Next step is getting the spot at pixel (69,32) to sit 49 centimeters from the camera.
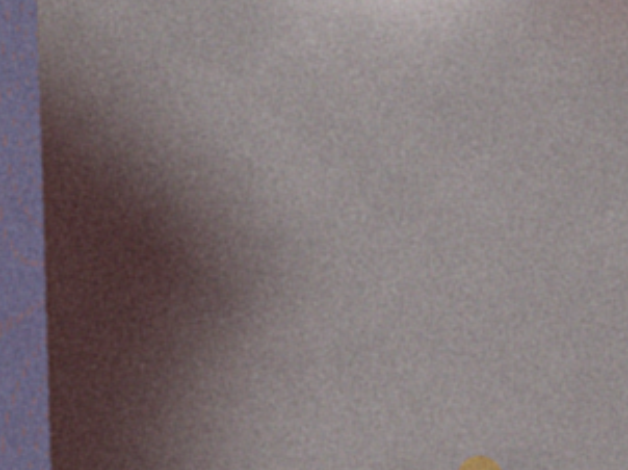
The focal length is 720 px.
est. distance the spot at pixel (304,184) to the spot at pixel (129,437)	17.5 centimeters
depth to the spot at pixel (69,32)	51.1 centimeters
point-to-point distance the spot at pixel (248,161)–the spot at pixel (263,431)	16.1 centimeters
